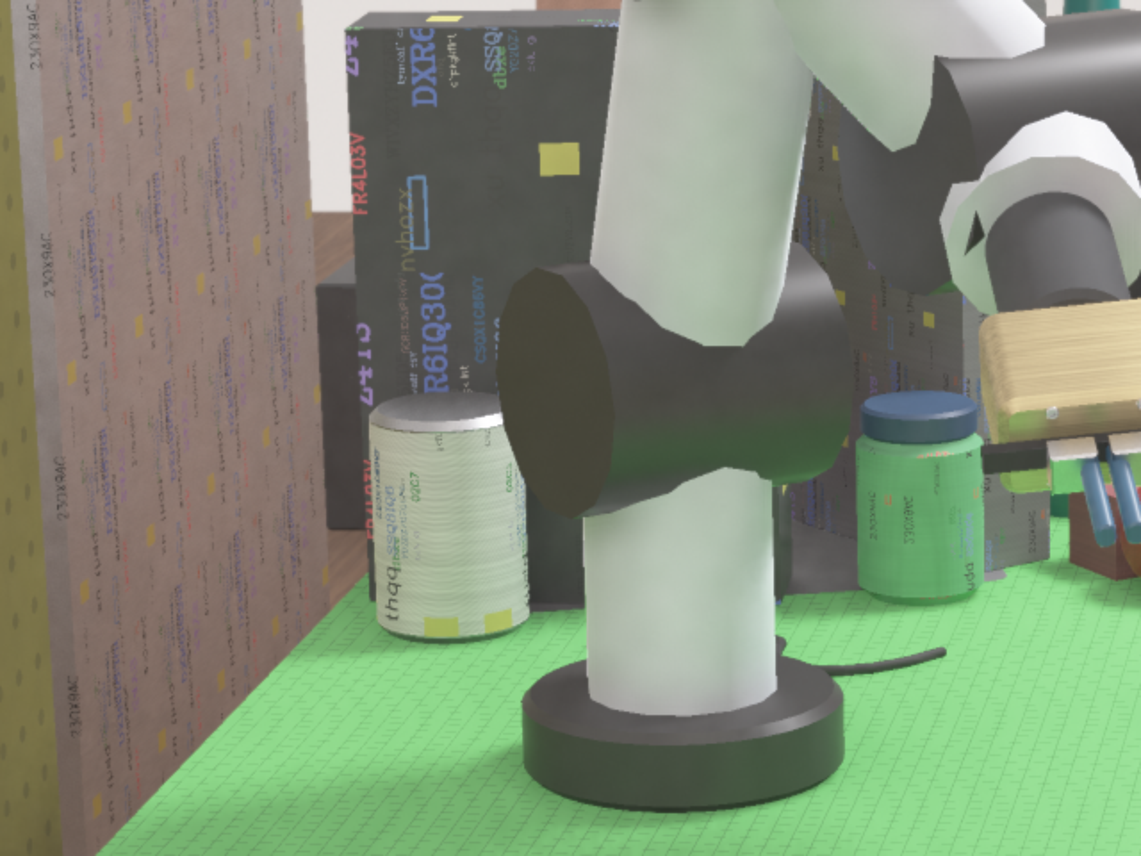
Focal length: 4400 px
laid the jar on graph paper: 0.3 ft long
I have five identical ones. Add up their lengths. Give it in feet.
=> 1.5 ft.
